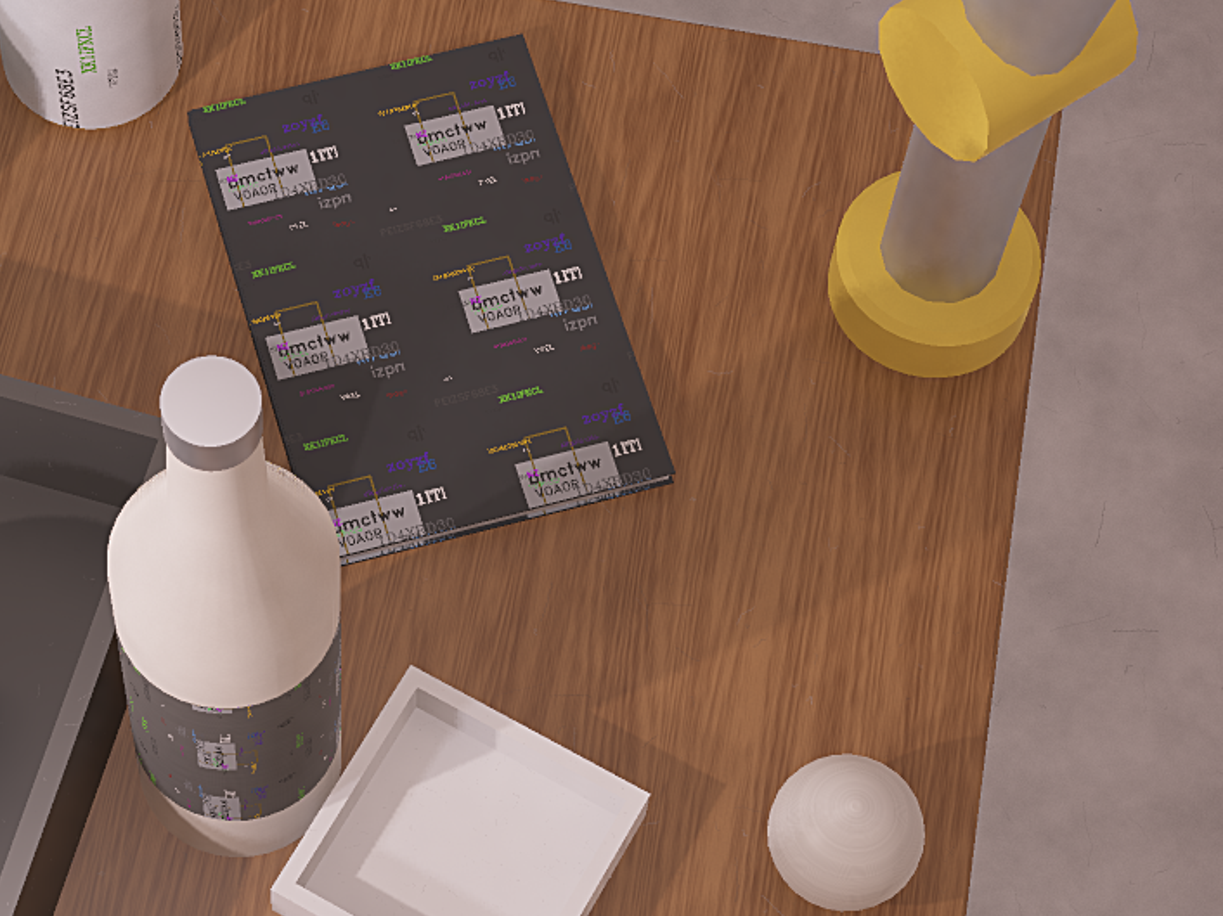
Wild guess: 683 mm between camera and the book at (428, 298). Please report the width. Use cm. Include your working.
Depth ≈ 136.0 cm
Endpoints: (254, 349), (597, 247)
Apparent size = √((597 - 254)² + (349 - 247)²) = 358 px
Focal length ≈ 3430 px
Physical size = depth · apparent size / focal length = 136.0 · 358 / 3430 = 14.2 cm
